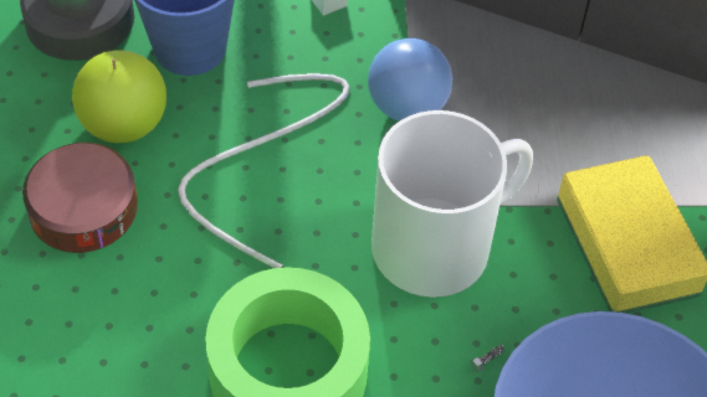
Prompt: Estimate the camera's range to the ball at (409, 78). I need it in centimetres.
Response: 101.4

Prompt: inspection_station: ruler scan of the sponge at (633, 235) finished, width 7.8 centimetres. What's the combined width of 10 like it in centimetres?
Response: 78

